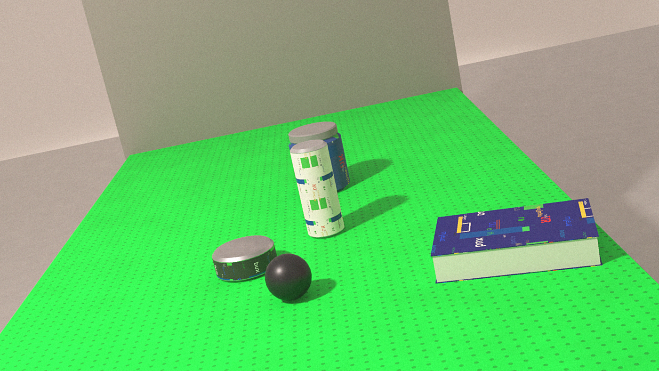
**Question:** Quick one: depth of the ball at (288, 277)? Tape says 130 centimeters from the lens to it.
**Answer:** You said it's 130 centimeters.

